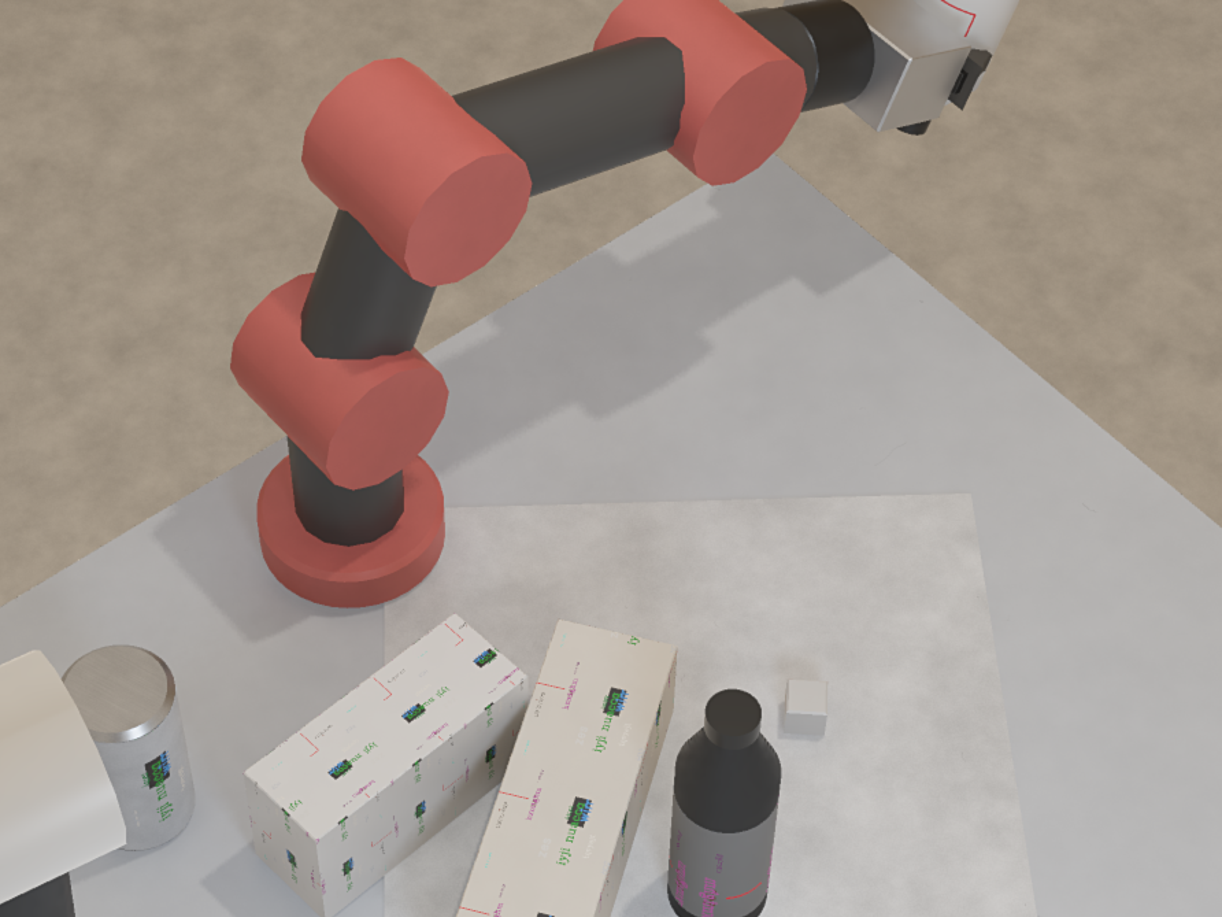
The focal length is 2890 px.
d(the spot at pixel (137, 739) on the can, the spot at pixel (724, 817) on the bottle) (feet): 1.1
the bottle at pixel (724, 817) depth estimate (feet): 5.1
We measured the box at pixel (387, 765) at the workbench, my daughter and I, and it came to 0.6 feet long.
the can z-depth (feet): 5.2
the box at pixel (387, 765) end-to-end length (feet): 0.6
